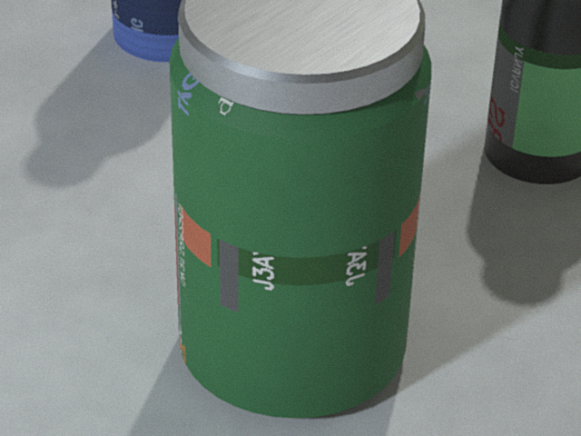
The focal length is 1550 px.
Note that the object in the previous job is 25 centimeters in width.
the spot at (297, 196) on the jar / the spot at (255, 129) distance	3 centimeters
